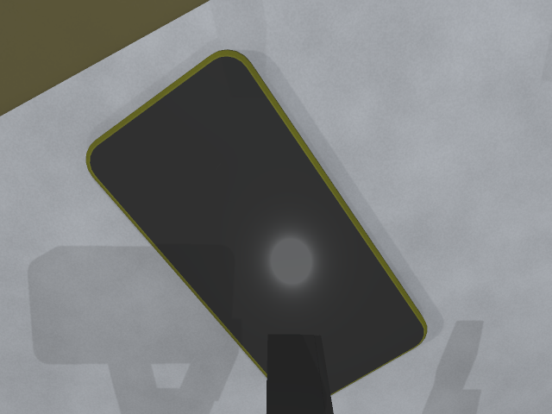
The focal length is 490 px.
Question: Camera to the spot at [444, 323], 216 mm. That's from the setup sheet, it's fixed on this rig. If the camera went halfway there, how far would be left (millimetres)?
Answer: 108

